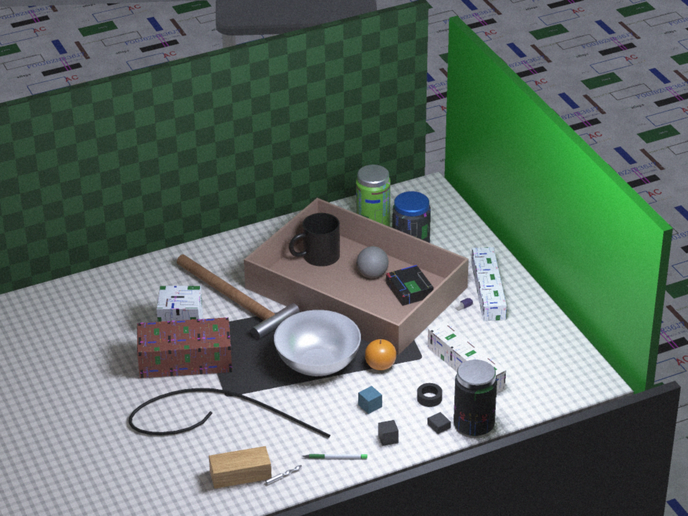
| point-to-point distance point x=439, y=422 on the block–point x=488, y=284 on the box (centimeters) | 41 |
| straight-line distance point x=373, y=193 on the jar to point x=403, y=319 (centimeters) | 36 |
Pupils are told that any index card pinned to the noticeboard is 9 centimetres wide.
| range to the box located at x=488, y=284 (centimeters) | 388 |
